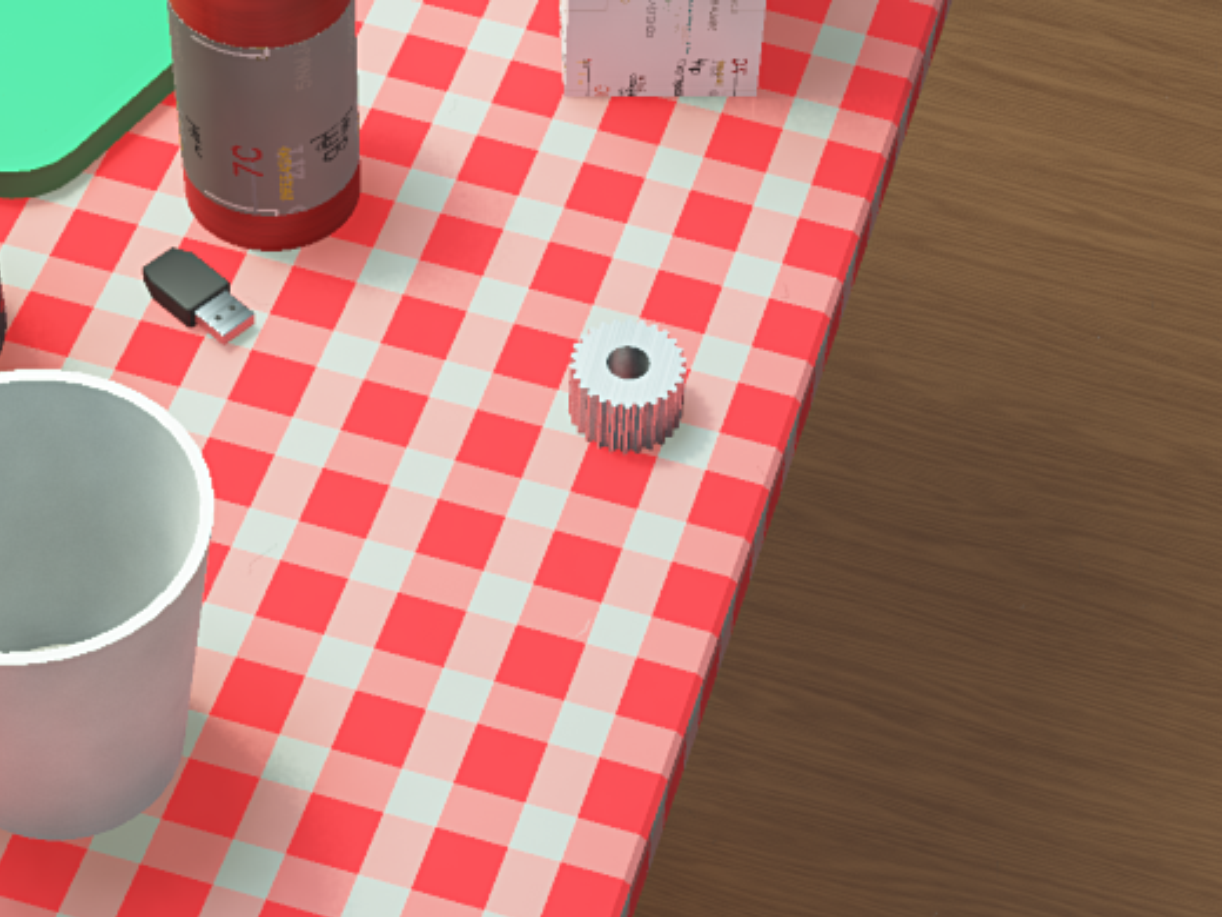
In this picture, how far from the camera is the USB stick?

The camera is 91.2cm from the USB stick.

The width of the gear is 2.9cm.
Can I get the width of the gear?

2.9cm

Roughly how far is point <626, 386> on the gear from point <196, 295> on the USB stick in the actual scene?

11.9cm

